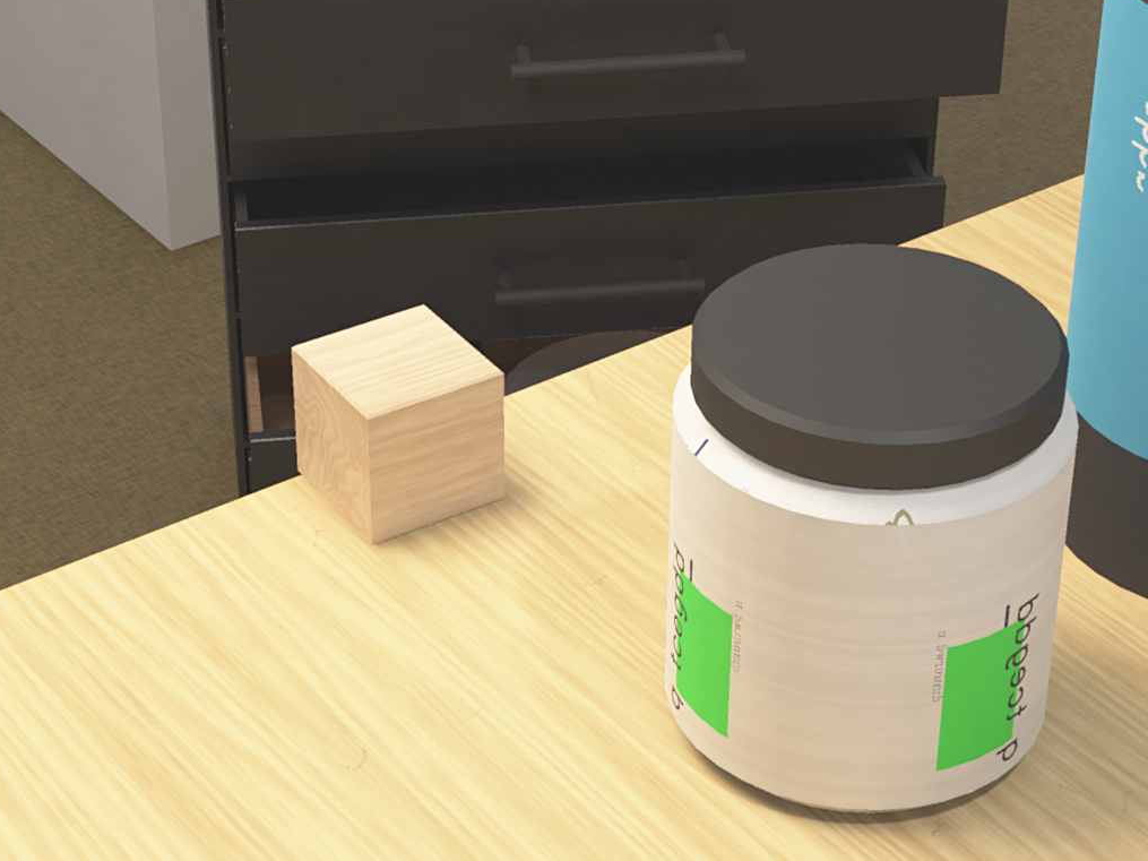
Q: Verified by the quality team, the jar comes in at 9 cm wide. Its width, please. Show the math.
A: Physical size ~ 9.0 cm (your figure)
There's nothing to calculate: the width is 9.0 cm.
